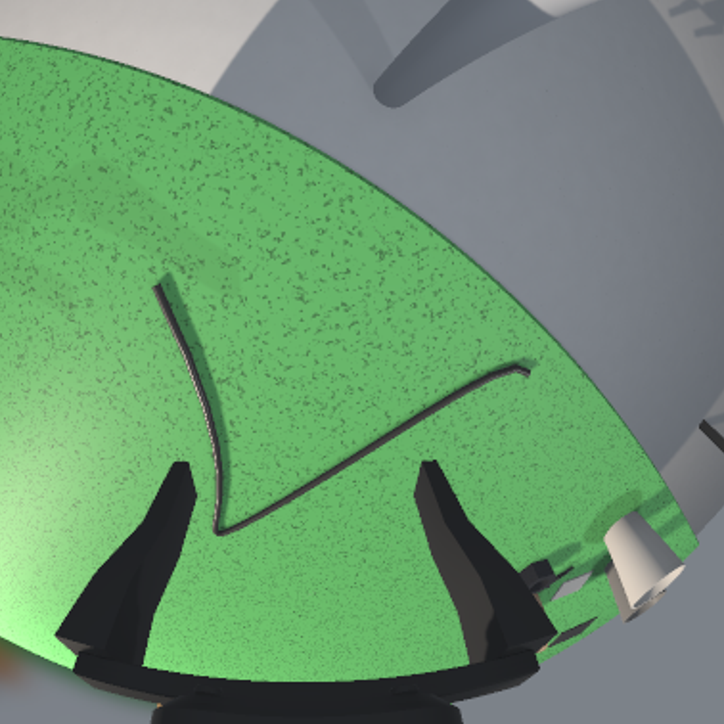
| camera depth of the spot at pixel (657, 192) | 95 cm |
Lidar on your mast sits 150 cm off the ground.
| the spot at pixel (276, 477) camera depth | 21 cm |
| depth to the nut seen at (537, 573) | 31 cm |
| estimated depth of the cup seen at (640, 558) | 27 cm |
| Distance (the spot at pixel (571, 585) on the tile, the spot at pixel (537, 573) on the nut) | 15 cm |
